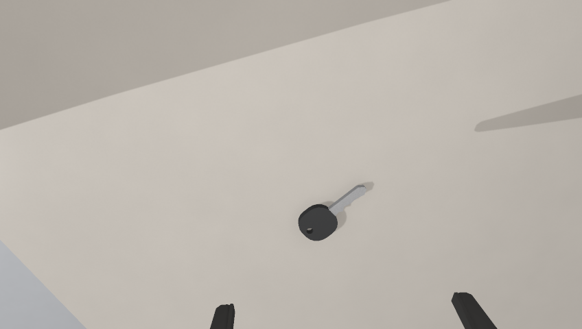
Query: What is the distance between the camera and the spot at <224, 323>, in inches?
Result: Around 4.2 inches
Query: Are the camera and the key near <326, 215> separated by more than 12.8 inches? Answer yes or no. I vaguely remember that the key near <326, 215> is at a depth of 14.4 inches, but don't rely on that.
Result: No
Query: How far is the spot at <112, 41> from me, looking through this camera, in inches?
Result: Around 5.9 inches
